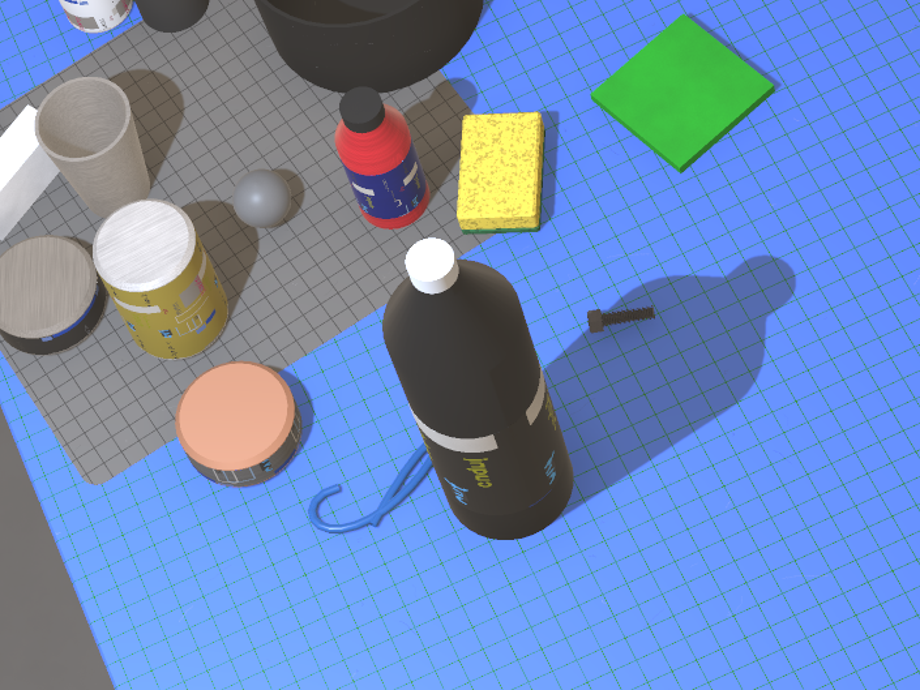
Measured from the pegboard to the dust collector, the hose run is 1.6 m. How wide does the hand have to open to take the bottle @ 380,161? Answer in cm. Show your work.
Depth ~ 236.4 cm
Opposite edges: (344, 170), (413, 144)
Span in pixels = sqrt((413 - 344)**2 + (170 - 144)**2) = 74 px
Focal length ~ 3390 px
Actual span = depth * span in pixels / focal length = 236.4 * 74 / 3390 = 5.2 cm
